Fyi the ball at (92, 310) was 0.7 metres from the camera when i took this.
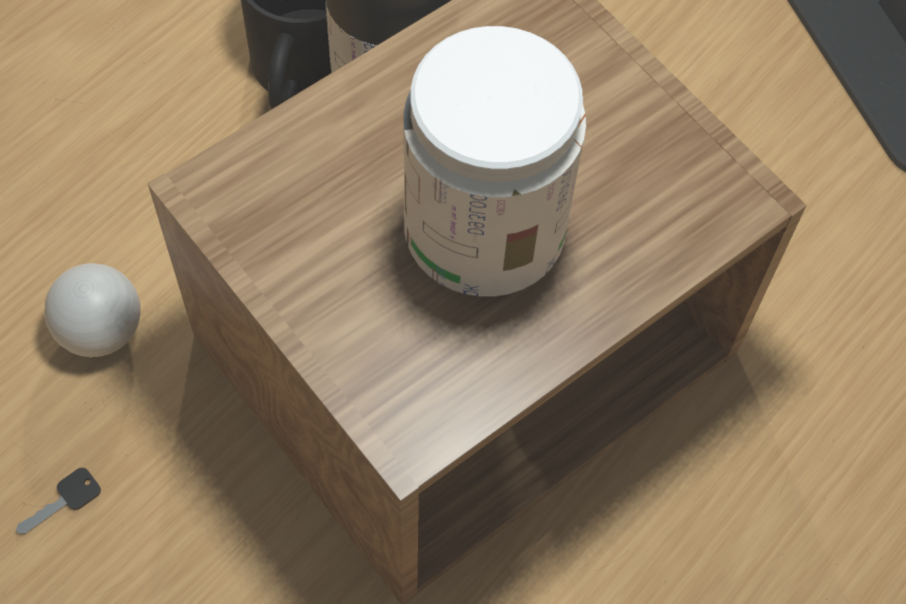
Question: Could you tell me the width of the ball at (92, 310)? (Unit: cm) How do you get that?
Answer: Distance = 70.0 cm (given)
Edge pixels: (44, 310), (140, 310)
Apparent span = 140 - 44 = 96 px
Focal length ≈ 1460 px
Physical span = distance × apparent span / focal length = 70.0 × 96 / 1460 = 4.6 cm
